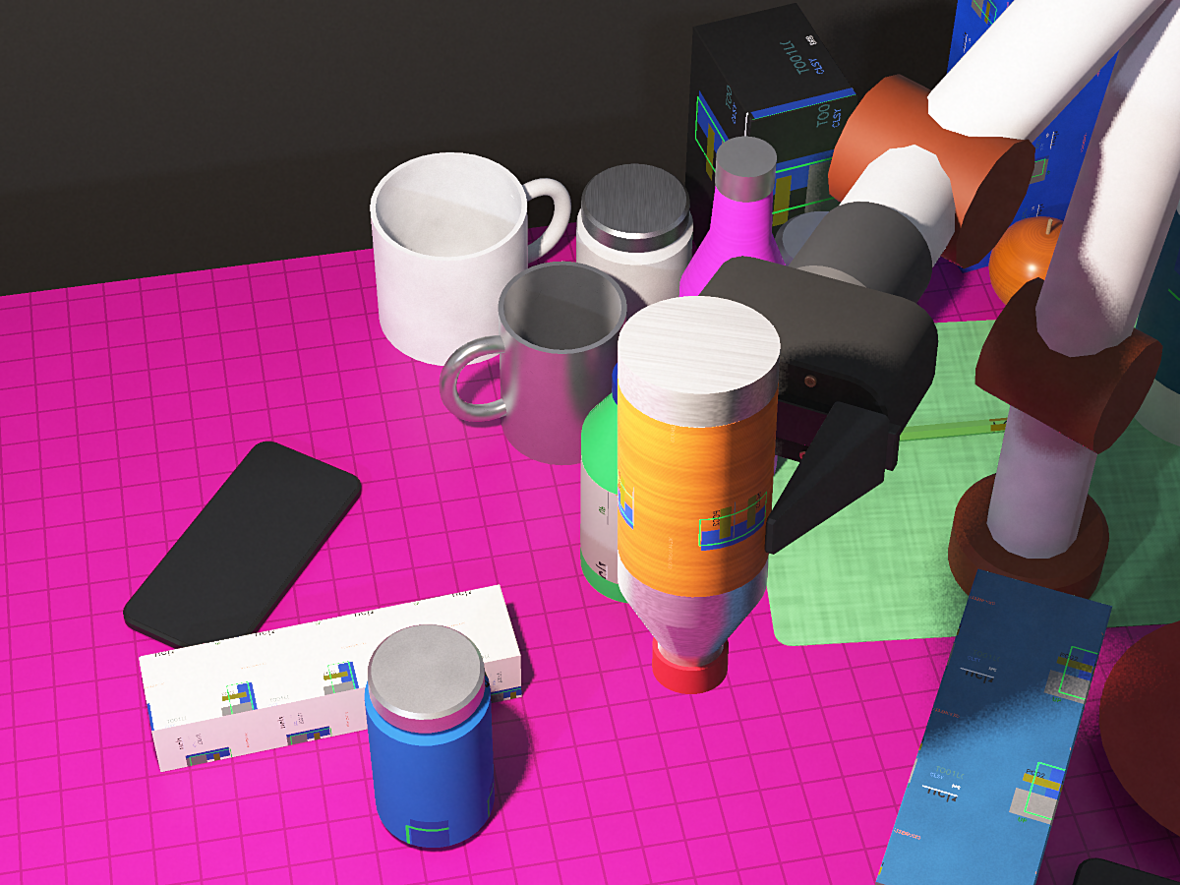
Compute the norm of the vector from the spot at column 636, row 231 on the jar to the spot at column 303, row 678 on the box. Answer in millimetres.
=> 321
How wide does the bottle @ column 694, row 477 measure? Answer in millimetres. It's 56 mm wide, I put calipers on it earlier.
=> 56
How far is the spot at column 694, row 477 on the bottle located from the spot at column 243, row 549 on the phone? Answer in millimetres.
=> 518
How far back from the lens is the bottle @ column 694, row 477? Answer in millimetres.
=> 875
